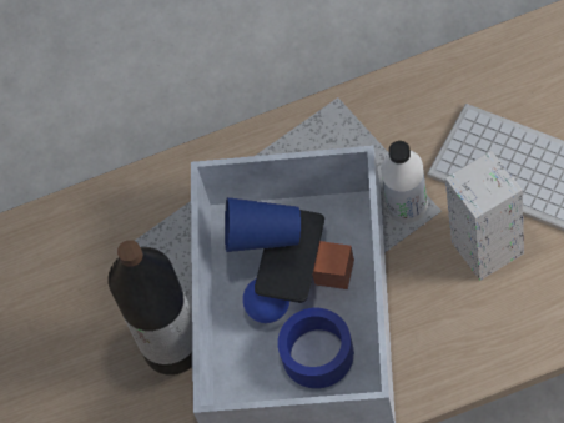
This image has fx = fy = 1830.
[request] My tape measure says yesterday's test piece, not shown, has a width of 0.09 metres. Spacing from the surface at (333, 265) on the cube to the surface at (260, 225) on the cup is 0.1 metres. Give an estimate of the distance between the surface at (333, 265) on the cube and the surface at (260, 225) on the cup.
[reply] 0.1 metres.
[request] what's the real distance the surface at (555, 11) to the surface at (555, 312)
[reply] 0.39 metres.
